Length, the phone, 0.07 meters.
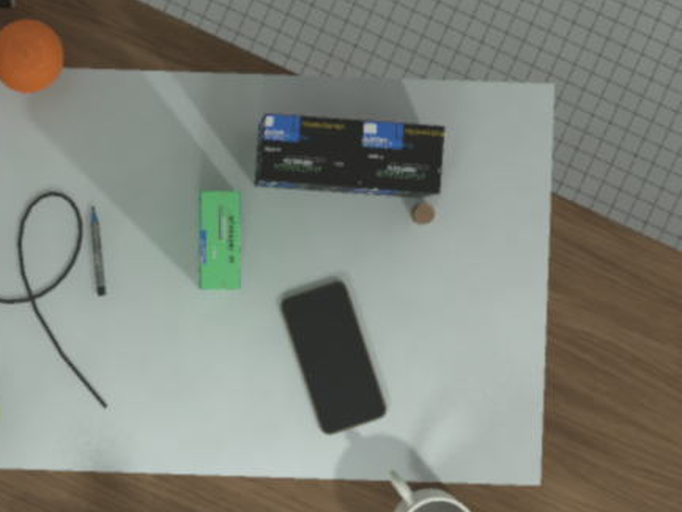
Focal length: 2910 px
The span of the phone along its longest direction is 0.07 meters.
